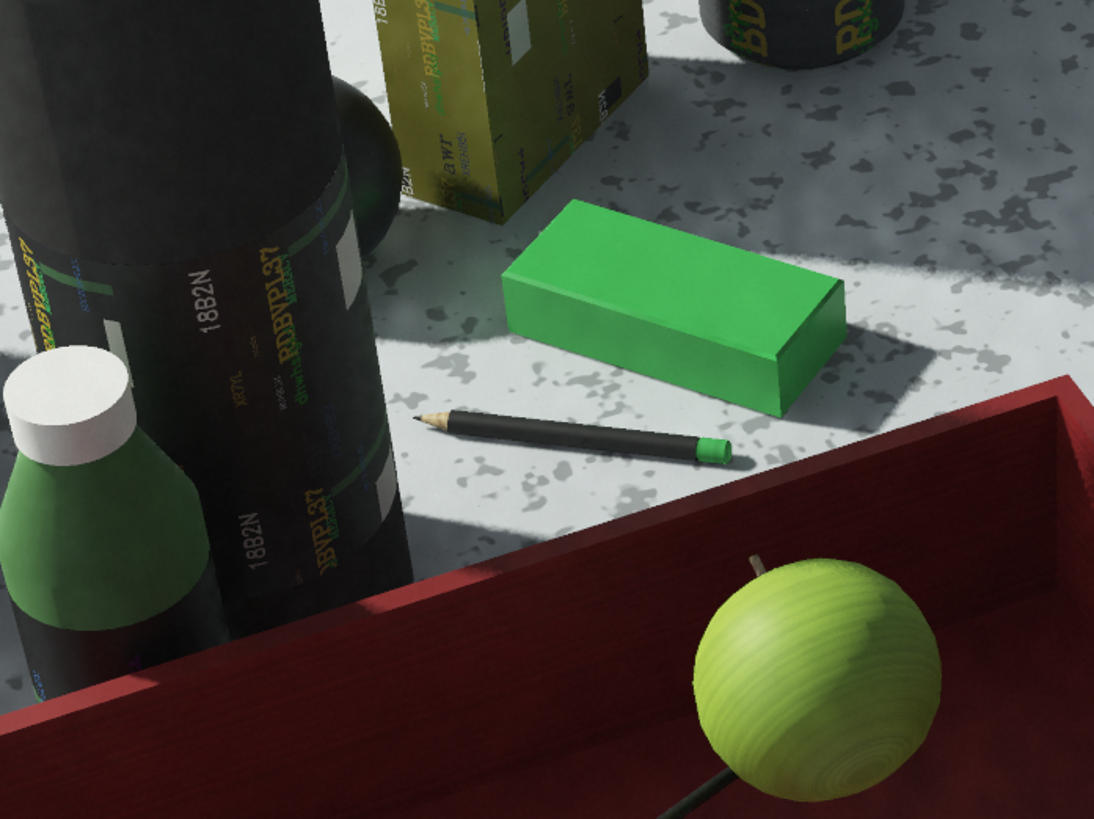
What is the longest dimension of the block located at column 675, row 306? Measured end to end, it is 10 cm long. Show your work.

Physical size: about 10.0 cm (your figure)
So the length is 10.0 cm.
